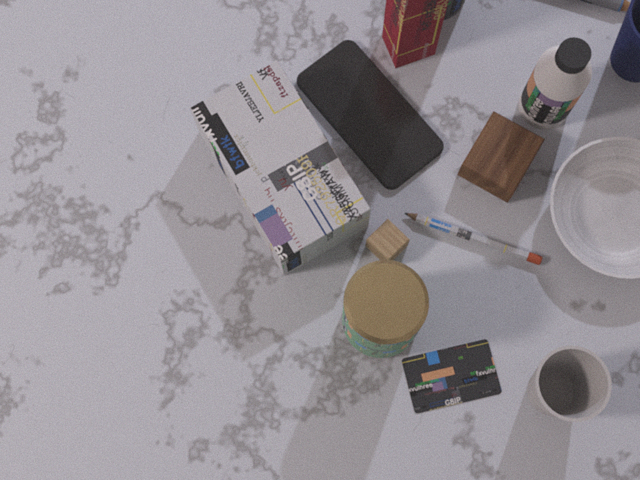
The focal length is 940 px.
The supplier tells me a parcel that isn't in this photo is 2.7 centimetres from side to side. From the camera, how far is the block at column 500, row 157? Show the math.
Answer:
Physical size ≈ 5.8 cm
Endpoints: (475, 142), (526, 171)
Size in pixels = √((526 - 475)² + (171 - 142)²) = 59 px
Distance from the camera = focal length × physical size / size in pixels = 940 × 5.8 / 59 = 92.4 cm
